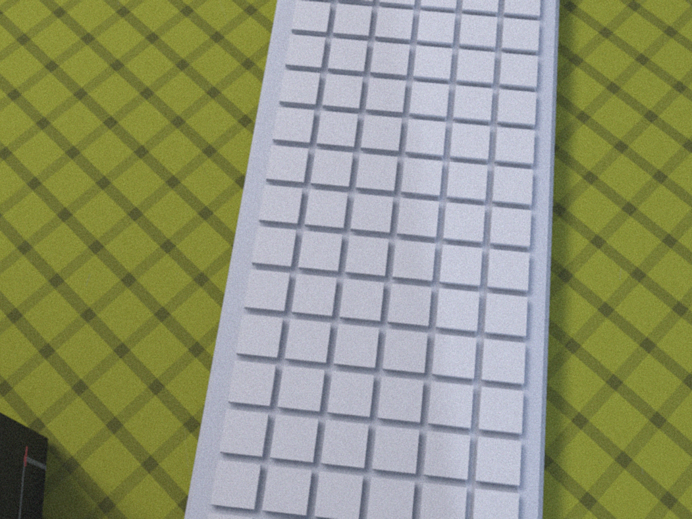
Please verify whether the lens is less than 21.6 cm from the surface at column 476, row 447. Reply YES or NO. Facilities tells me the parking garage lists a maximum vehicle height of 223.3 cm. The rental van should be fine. NO
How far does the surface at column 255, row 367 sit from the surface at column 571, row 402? Estimated: 12.6 cm.
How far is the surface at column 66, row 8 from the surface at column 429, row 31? The distance is about 17.6 cm.
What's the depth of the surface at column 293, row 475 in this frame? The camera is 32.1 cm from the surface at column 293, row 475.
